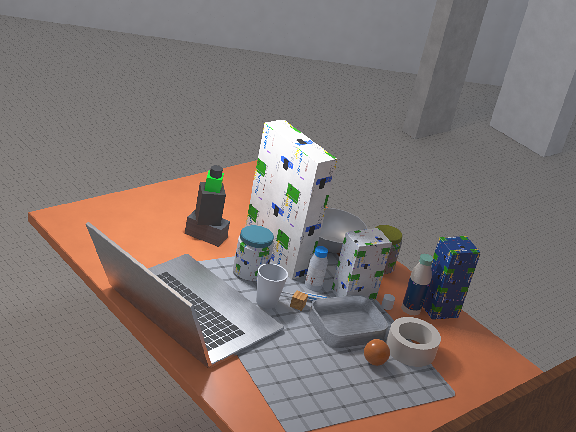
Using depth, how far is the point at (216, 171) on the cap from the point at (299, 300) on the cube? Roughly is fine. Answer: Close to 37cm.
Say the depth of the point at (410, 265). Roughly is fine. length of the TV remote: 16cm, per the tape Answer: Roughly 372cm.
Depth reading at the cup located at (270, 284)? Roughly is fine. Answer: That's 213cm.
